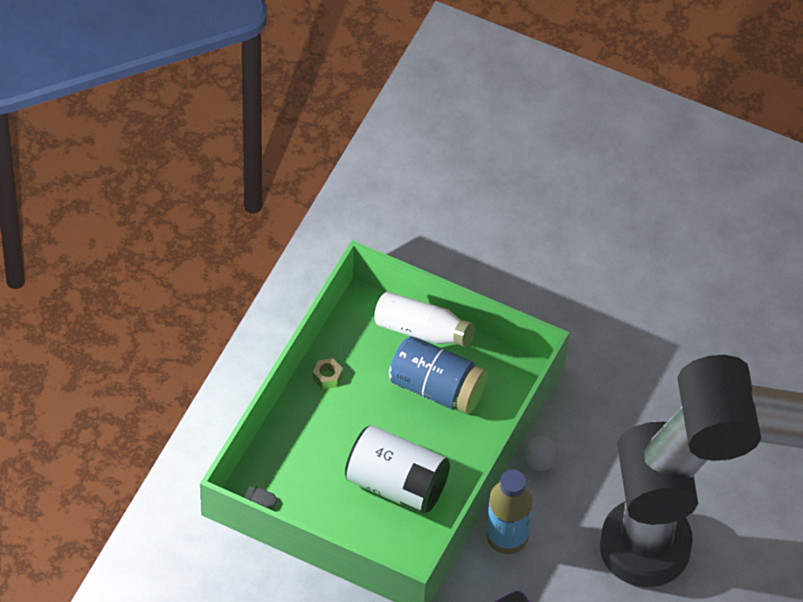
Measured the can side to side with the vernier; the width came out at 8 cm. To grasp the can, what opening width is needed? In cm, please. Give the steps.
Actual span ≈ 8.0 cm (your figure)
So the width is 8.0 cm.
